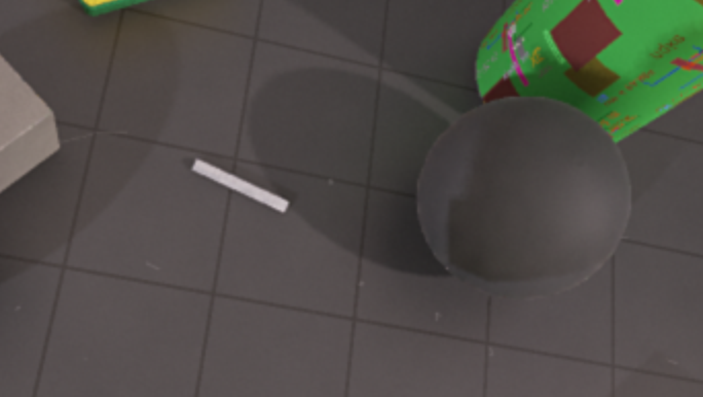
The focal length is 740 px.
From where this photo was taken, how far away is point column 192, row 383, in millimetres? 233
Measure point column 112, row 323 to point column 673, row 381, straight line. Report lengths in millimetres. 207
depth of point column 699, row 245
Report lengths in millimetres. 311
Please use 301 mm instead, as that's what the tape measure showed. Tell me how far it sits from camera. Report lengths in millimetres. 301
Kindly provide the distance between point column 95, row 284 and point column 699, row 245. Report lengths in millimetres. 228
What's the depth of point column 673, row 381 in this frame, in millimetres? 278
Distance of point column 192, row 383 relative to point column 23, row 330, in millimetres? 55
